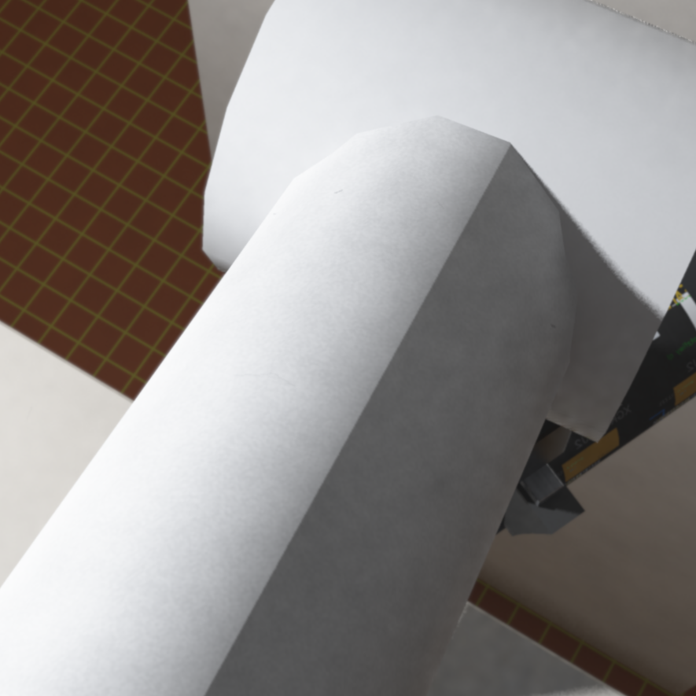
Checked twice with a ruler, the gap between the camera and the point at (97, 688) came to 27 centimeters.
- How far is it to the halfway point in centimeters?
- 13.5 centimeters
